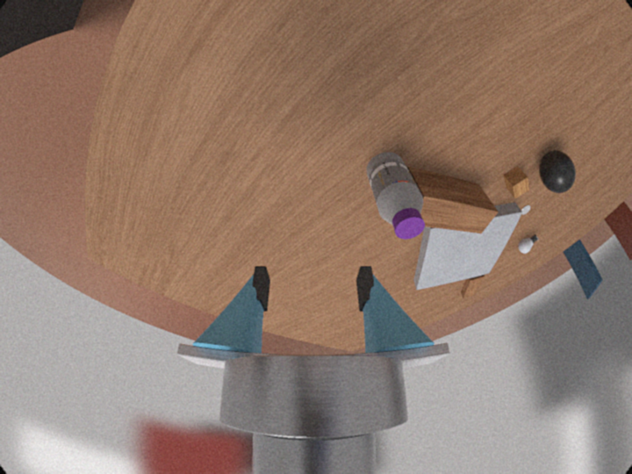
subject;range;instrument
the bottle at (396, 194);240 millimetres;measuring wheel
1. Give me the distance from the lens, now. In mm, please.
240 millimetres
